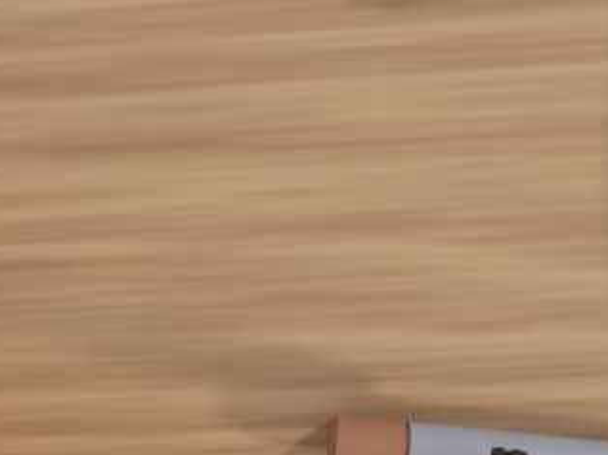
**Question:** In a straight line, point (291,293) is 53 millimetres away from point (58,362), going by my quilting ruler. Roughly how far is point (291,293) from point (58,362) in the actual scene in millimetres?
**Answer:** 53 millimetres

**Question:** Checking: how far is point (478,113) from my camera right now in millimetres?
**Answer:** 182 millimetres

